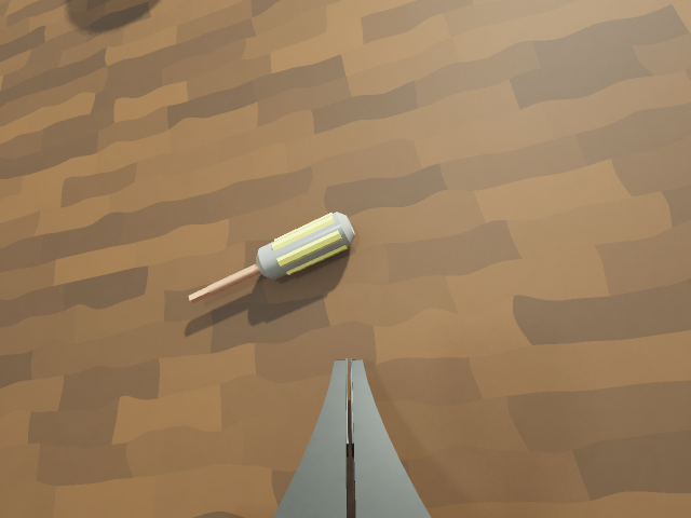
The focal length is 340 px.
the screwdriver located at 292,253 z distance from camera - 13.8 cm
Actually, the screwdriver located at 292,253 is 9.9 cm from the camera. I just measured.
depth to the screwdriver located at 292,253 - 9.9 cm
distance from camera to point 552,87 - 10.4 cm
